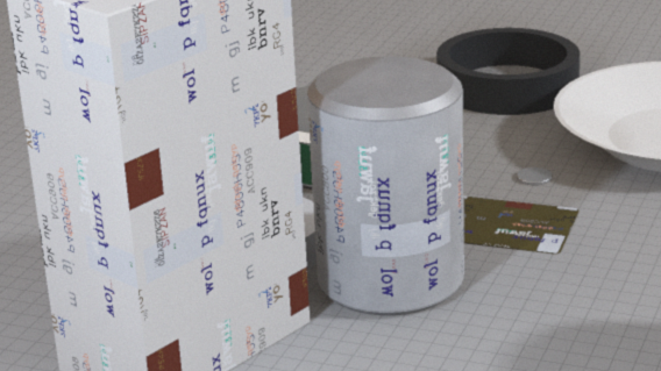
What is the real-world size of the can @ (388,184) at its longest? The overall length of the can @ (388,184) works out to 126 millimeters.
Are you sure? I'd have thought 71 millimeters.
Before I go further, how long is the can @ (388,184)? The longest visible dimension of the can @ (388,184) is 126 millimeters.
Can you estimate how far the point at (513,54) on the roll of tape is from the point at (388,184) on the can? Between the point at (388,184) on the can and the point at (513,54) on the roll of tape, the distance is 348 millimeters.
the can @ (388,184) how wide The can @ (388,184) has a width of 71 millimeters.
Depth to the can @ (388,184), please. The distance between the lens and the can @ (388,184) is 762 millimeters.
